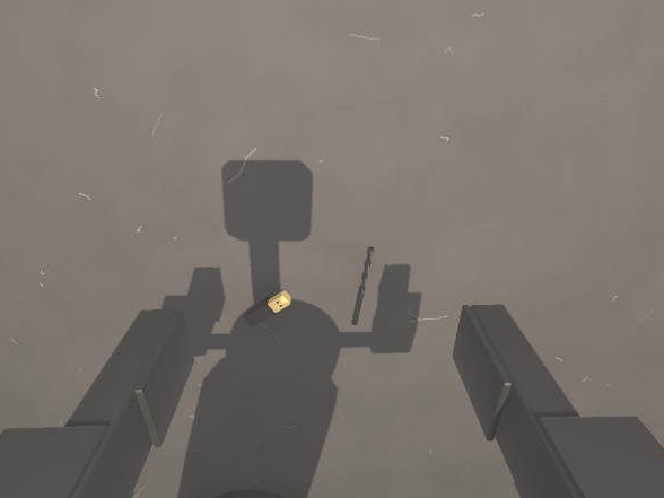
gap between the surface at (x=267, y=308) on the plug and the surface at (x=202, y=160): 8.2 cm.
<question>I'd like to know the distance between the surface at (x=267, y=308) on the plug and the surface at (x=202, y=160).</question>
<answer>8.2 cm</answer>
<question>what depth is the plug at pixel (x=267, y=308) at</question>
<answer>20.4 cm</answer>
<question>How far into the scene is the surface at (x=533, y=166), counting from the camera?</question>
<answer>18 cm</answer>
